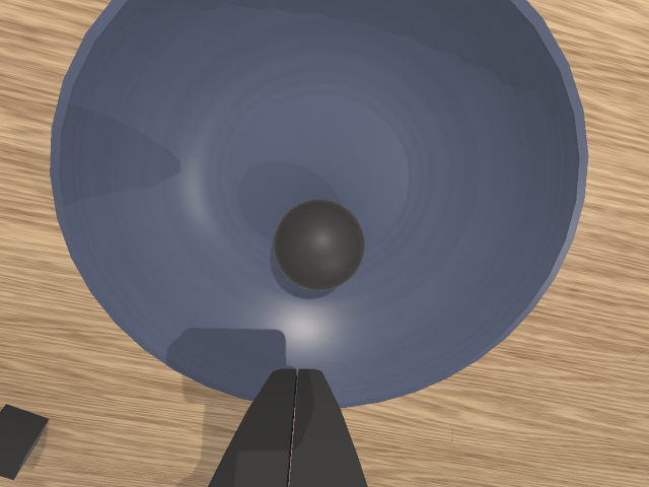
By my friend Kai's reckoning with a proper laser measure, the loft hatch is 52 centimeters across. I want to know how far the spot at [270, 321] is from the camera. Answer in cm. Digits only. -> 21.9
